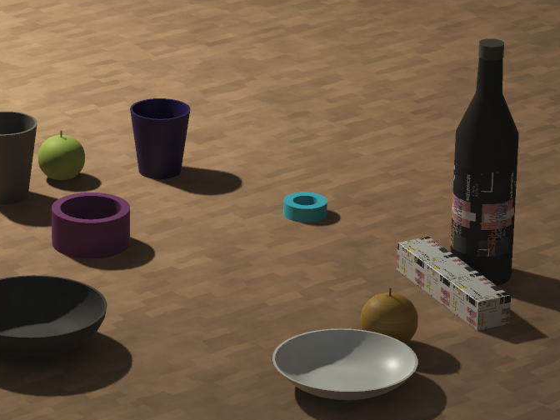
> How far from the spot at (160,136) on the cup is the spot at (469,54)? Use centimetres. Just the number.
68
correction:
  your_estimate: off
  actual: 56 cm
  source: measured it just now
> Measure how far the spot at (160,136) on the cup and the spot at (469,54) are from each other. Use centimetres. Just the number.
56
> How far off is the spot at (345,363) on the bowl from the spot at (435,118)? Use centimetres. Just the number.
67
